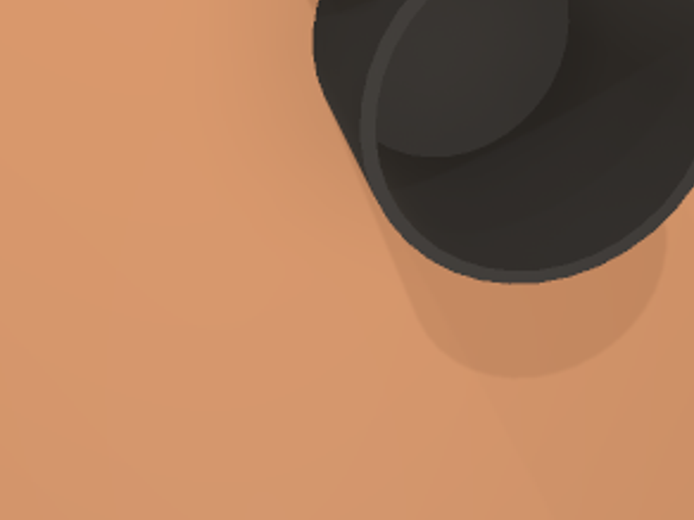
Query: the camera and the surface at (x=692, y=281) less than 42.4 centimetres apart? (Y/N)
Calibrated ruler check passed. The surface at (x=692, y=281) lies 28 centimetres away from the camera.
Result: Y
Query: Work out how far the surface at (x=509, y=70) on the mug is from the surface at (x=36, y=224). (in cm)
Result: 12.1 centimetres
